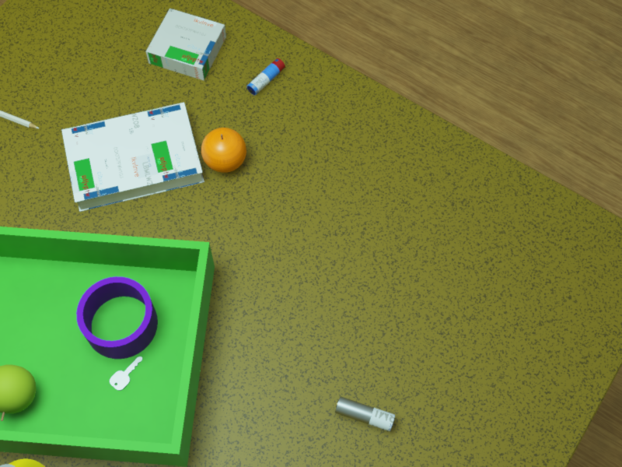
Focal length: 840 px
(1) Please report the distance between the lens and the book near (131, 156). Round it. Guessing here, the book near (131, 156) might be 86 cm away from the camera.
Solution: 115 cm
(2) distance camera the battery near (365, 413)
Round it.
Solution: 101 cm
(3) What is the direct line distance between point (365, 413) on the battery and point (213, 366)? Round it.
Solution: 20 cm
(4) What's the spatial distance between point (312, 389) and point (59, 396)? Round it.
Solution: 31 cm
